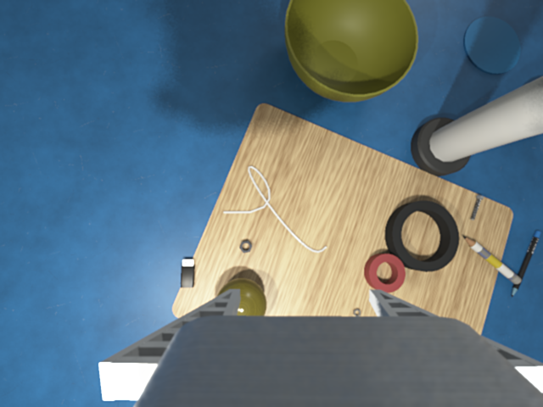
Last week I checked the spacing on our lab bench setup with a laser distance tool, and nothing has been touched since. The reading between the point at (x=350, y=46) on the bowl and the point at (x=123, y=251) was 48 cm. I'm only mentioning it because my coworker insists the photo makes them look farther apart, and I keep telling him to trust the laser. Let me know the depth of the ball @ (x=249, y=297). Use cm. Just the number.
39.4
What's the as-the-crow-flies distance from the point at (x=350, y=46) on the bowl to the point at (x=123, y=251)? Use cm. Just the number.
48
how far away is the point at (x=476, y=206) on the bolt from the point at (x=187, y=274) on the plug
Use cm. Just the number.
46.4
